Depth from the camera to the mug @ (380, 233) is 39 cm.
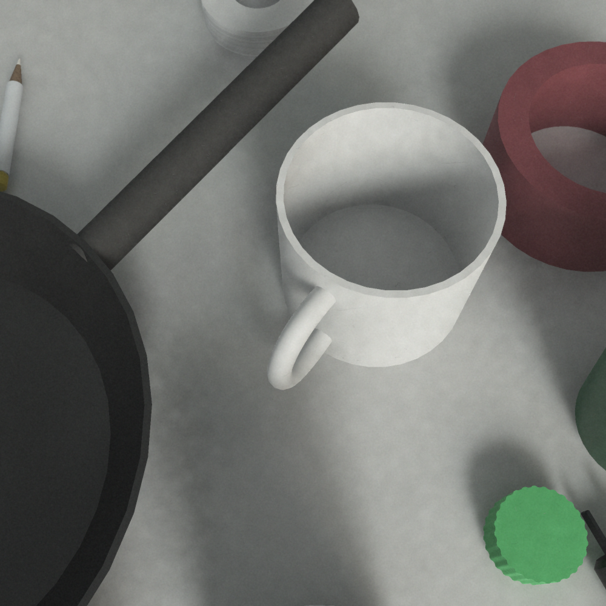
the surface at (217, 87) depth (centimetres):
43.9
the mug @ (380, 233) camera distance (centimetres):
39
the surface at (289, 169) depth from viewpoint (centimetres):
31.1
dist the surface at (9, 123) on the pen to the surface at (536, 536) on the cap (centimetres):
37.1
